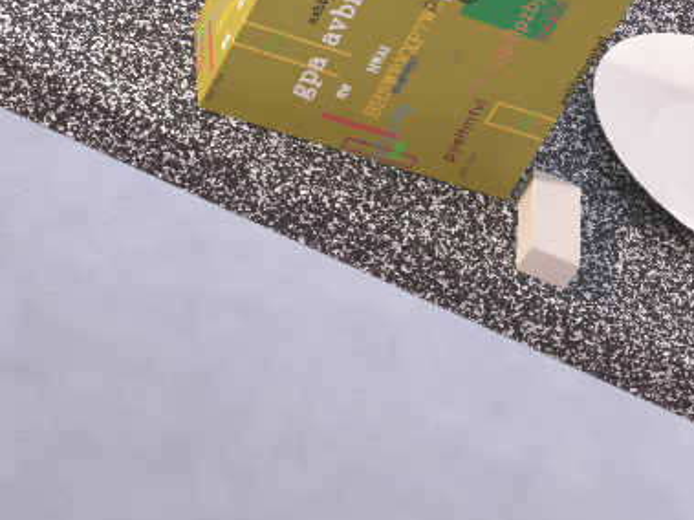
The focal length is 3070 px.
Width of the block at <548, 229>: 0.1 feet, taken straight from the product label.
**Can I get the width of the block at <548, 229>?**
0.1 feet

